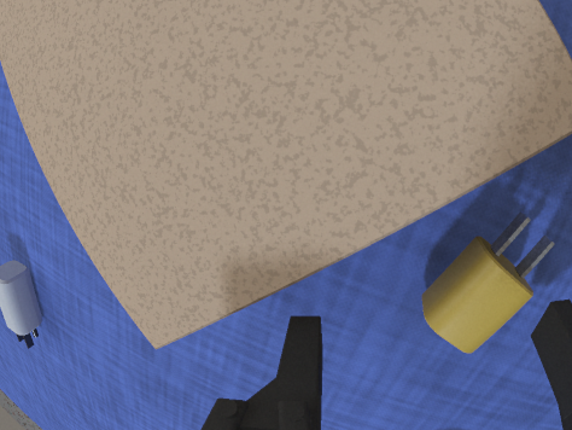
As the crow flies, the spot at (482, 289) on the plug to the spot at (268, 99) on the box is 7.7cm.
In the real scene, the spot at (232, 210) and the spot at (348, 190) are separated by 2.5cm, point to point.
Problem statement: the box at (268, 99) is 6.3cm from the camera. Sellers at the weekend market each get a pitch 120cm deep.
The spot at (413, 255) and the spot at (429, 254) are 0.6cm apart.
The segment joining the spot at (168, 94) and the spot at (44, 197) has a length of 15.1cm.
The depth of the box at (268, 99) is 6.3cm.
